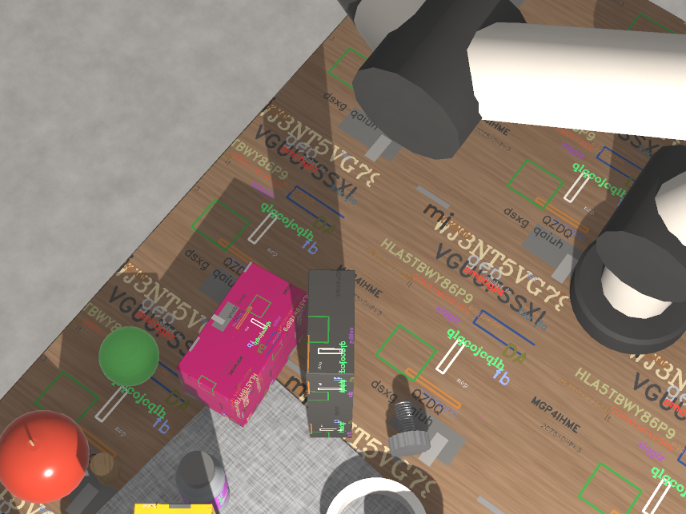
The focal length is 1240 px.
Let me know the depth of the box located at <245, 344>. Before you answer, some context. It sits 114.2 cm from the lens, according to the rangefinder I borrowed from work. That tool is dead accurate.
According to the information above, 114.2 cm.

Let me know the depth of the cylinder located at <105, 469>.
It's 113.1 cm away.

